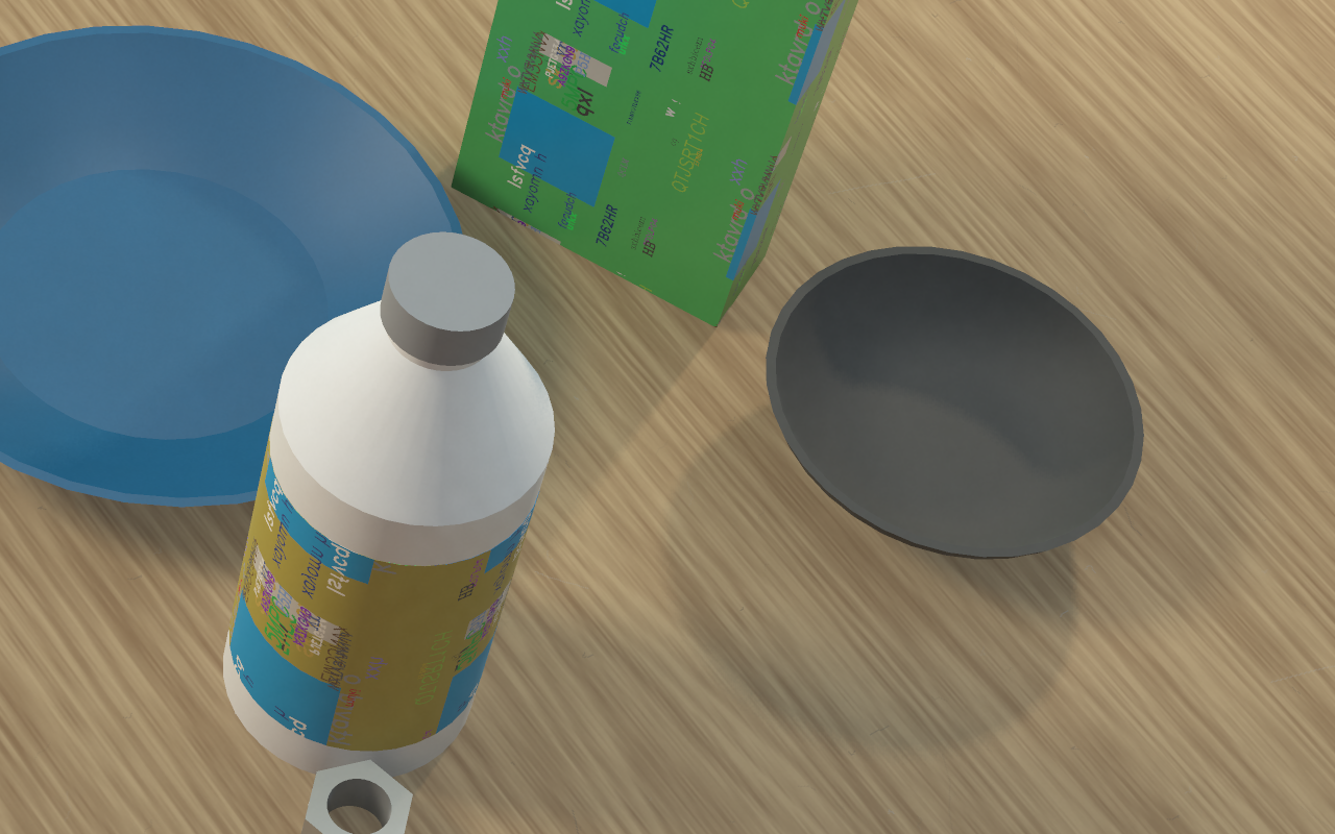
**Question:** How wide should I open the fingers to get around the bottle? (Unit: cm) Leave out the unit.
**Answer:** 6.7

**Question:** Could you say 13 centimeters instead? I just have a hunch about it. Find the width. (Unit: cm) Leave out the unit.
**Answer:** 6.7

